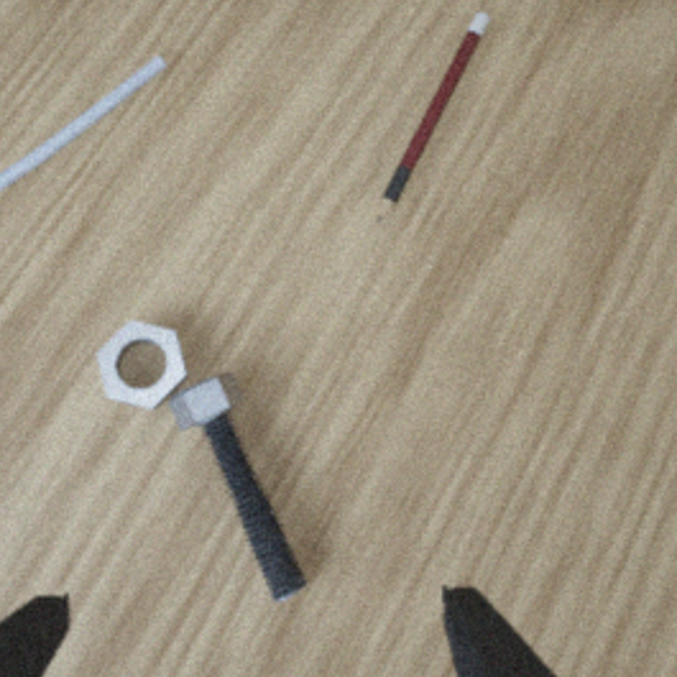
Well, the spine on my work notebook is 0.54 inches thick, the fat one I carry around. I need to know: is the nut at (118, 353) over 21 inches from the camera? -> No
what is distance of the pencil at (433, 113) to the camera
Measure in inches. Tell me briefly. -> About 15.1 inches from the camera.
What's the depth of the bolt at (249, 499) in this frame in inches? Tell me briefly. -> Roughly 13.5 inches from the viewpoint.
